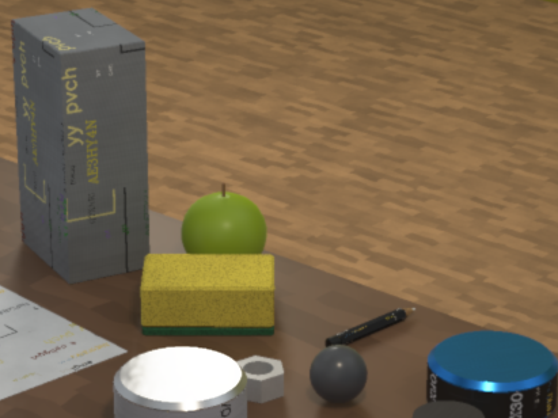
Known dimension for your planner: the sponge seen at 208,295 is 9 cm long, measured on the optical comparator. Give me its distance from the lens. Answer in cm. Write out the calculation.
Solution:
Real span ≈ 9.0 cm (given)
Edges: (141, 295), (273, 295)
Span in the image = 273 - 141 = 132 px
Focal length ≈ 2150 px
Distance from the camera = focal length × real span / span in the image = 2150 × 9.0 / 132 = 146.6 cm
